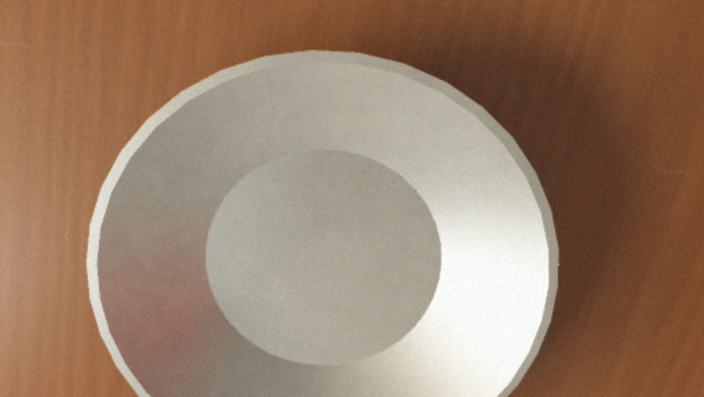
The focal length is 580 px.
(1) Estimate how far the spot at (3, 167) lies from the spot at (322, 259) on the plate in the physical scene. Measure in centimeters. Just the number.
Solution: 10.9
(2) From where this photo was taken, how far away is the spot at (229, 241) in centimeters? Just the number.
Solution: 19.4
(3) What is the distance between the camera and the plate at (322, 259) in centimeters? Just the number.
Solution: 19.7
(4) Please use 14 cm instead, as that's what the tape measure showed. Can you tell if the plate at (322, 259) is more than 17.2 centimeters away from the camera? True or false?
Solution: false
